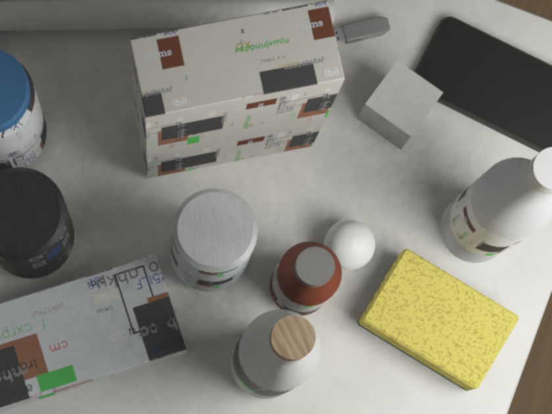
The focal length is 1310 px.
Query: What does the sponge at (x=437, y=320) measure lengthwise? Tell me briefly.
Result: That's around 11.3 centimetres.
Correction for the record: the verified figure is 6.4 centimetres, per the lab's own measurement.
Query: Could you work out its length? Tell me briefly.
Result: 6.4 centimetres, as you mentioned.
